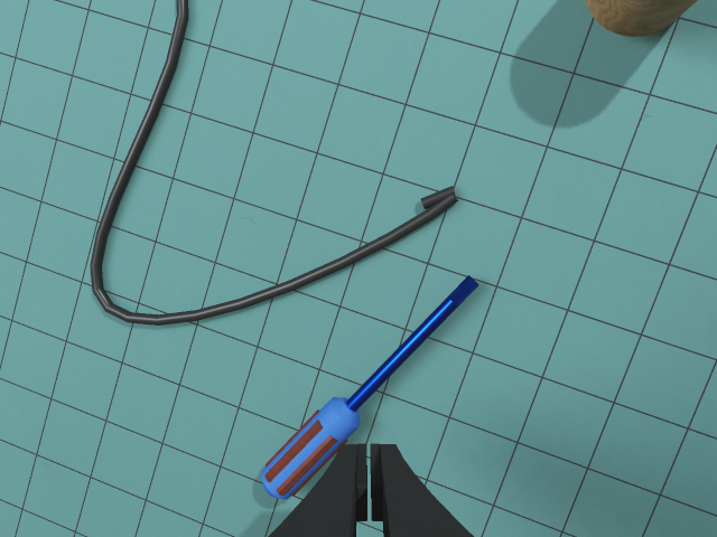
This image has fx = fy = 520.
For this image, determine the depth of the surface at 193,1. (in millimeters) 185 millimeters.
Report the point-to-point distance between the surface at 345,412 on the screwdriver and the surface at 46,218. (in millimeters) 136 millimeters.
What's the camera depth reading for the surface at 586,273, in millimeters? 172 millimeters.
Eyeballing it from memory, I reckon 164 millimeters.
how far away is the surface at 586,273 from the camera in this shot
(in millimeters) 172 millimeters.
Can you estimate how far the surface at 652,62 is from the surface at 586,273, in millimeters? 70 millimeters.
